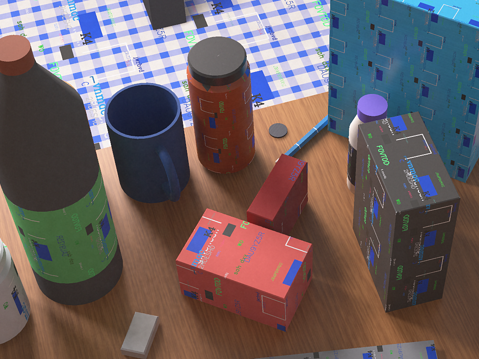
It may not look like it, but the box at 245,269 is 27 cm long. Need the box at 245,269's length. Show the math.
Physical size = 27.0 cm (as stated)
There's nothing to calculate: the length is 27.0 cm.
